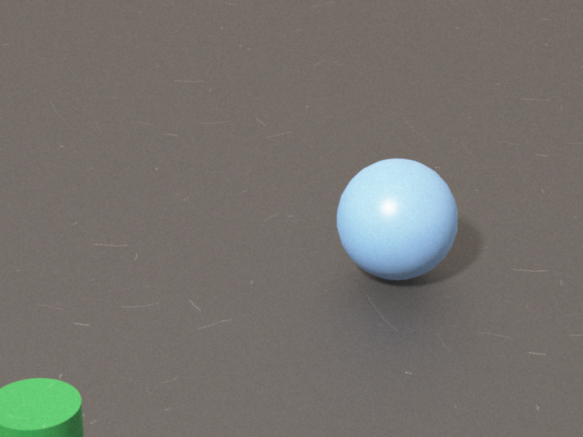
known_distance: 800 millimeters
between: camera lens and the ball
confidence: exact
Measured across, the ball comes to 55 millimeters.
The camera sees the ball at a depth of 800 millimeters.
